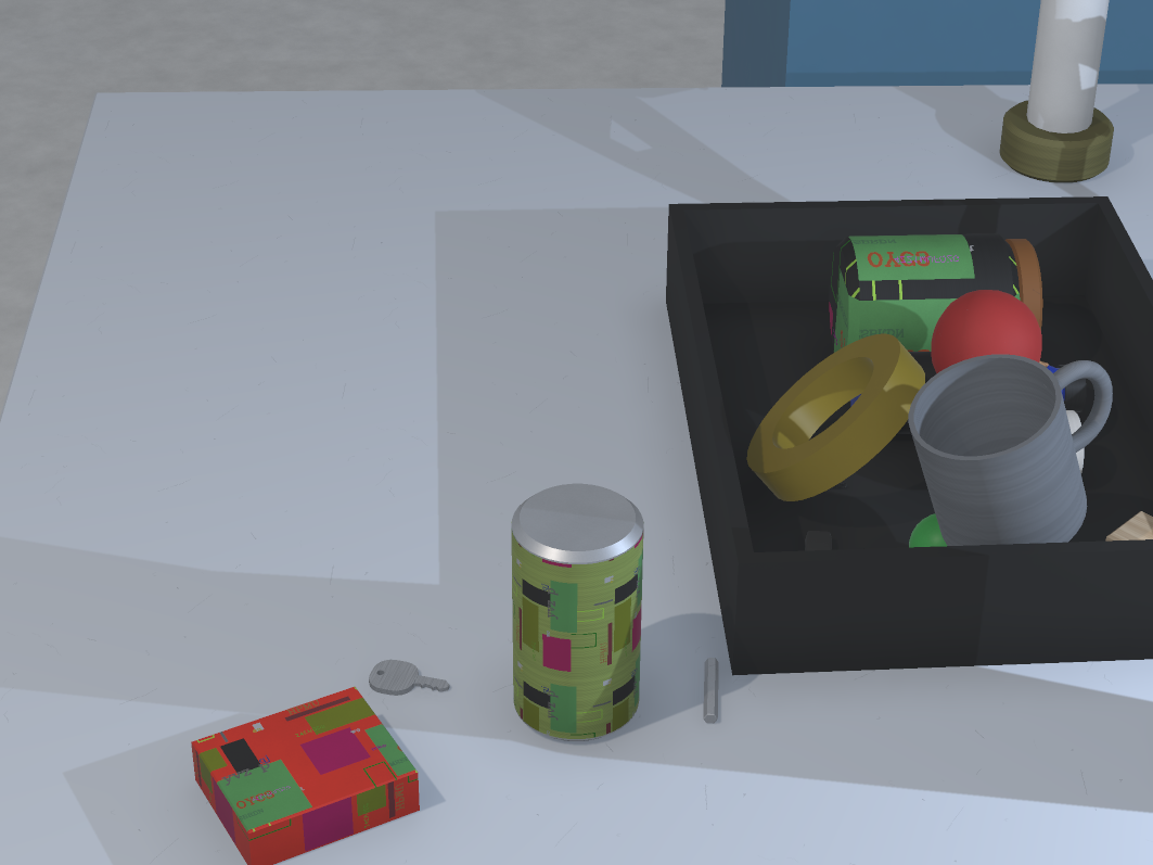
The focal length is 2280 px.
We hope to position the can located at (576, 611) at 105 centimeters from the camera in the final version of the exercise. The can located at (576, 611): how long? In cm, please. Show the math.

Depth ~ 116.1 cm
Edges: (577, 484), (577, 740)
Apparent size = 740 - 484 = 256 px
Actual size = depth * apparent size / focal length = 116.1 * 256 / 2280 = 13.0 cm
